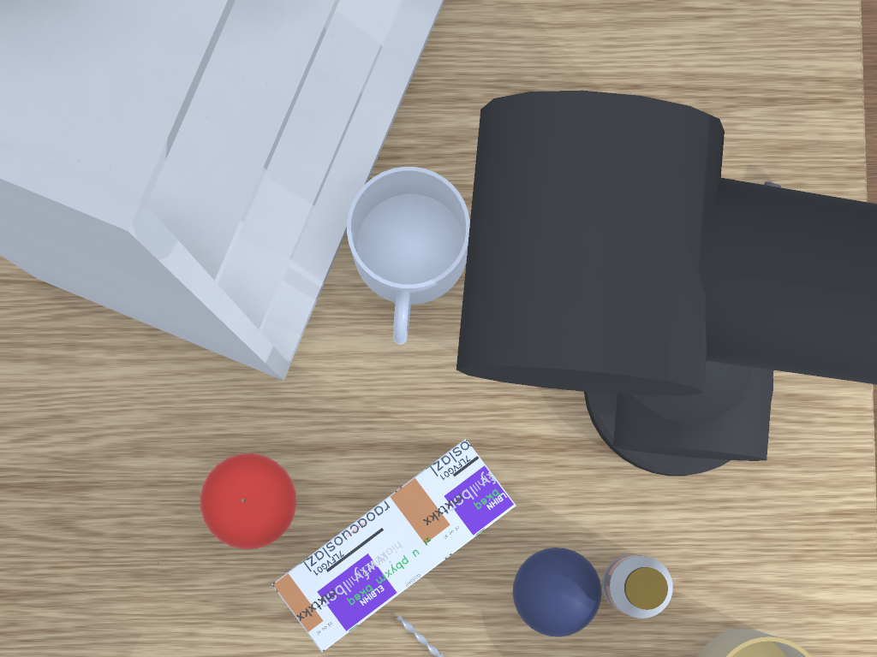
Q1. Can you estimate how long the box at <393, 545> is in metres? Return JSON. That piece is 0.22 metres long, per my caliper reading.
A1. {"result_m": 0.22}

